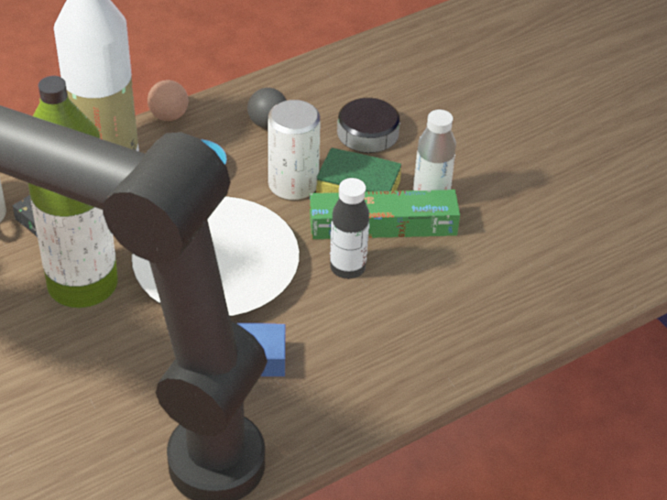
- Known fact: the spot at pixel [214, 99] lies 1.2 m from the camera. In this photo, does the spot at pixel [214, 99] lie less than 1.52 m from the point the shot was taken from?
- Yes
